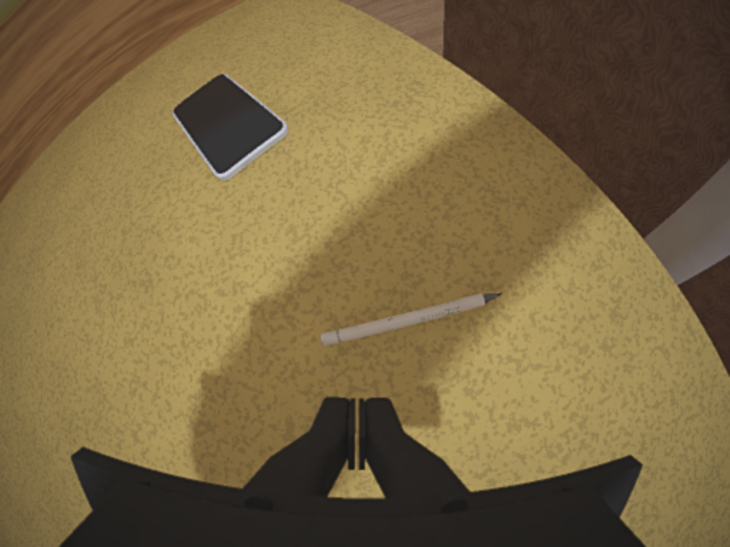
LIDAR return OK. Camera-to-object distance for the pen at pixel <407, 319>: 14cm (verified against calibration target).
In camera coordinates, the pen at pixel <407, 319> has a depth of 14cm.
